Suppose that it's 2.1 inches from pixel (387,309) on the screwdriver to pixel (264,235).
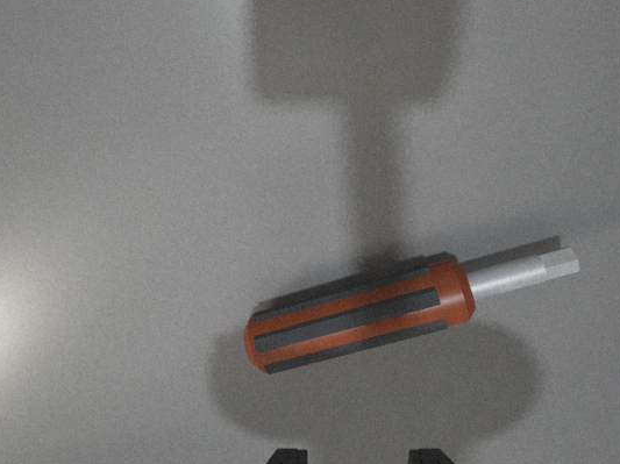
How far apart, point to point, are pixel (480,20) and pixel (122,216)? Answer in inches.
Measured in 3D, the distance from pixel (480,20) to pixel (122,216) is 5.4 inches.
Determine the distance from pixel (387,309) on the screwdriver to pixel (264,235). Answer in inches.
The segment joining pixel (387,309) on the screwdriver and pixel (264,235) has a length of 2.1 inches.
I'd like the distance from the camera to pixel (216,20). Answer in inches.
Seen from the camera, pixel (216,20) lies at a depth of 5.4 inches.
